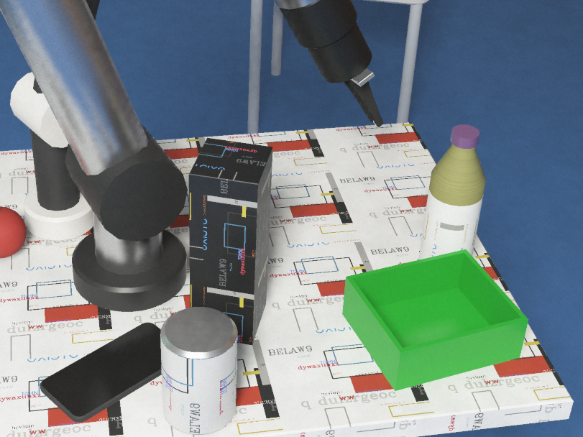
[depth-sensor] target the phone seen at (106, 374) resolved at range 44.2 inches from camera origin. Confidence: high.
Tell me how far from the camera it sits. 44.2 inches
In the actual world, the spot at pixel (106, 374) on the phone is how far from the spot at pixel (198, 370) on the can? 6 inches
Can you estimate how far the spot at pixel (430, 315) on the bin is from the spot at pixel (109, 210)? 15.1 inches
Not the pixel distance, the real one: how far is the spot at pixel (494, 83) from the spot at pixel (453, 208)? 79 inches
